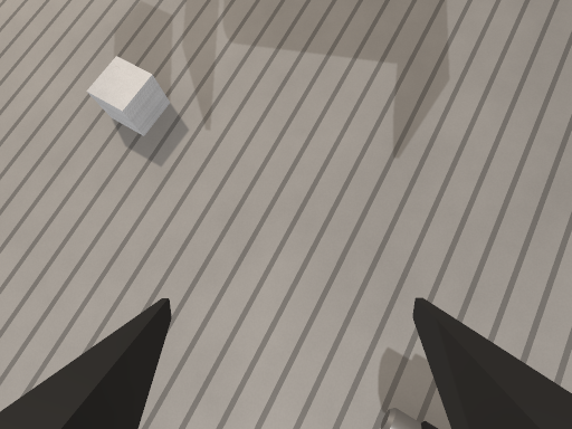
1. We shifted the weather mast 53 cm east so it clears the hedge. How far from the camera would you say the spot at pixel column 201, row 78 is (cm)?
Roughly 22.5 cm
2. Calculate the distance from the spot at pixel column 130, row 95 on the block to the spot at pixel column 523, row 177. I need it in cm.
Roughly 19.8 cm
